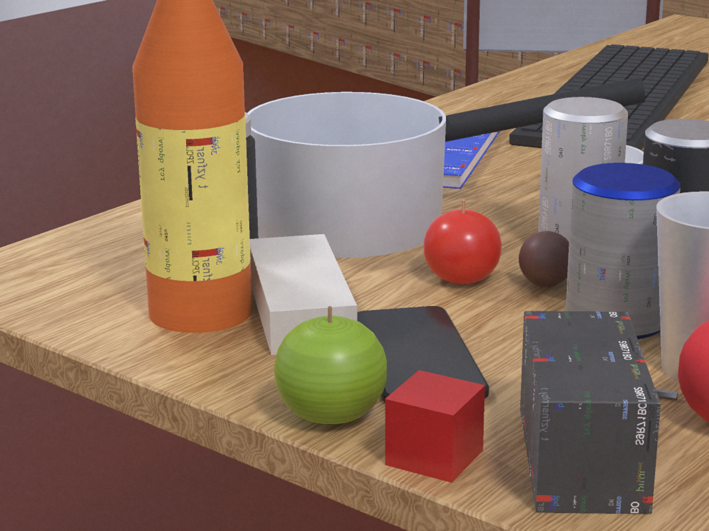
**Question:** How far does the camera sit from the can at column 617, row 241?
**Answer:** 37.9 inches.

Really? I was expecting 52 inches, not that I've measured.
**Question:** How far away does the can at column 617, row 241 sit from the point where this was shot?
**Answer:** 37.9 inches.

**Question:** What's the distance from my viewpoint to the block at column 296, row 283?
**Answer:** 39.6 inches.

